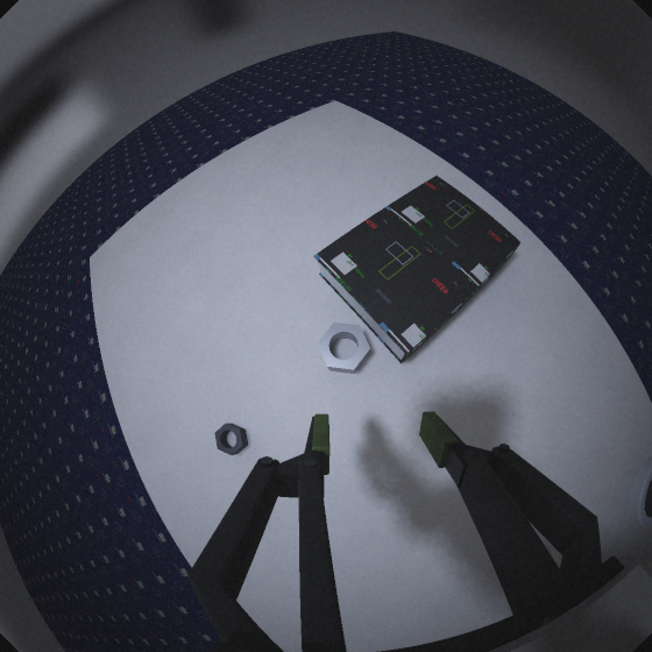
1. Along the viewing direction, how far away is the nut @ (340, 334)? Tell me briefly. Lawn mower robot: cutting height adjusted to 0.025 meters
The depth is 0.241 meters.
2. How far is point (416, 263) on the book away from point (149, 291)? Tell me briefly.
Somewhere around 0.314 meters.
